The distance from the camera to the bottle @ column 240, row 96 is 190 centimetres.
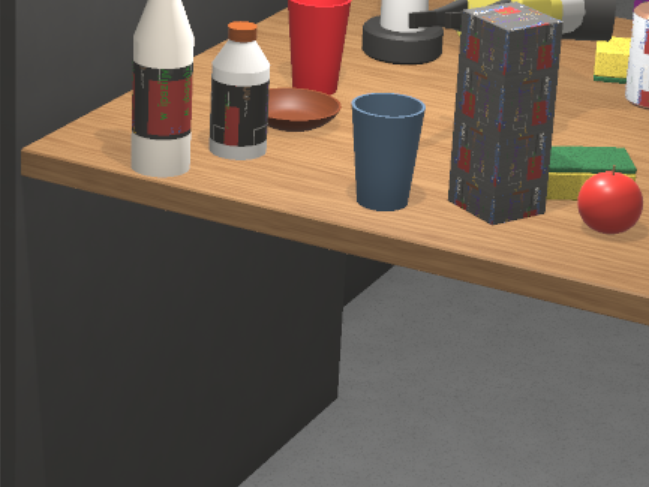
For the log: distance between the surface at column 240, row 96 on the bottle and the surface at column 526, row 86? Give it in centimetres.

Approximately 26 centimetres

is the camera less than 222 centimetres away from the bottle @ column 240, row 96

Yes

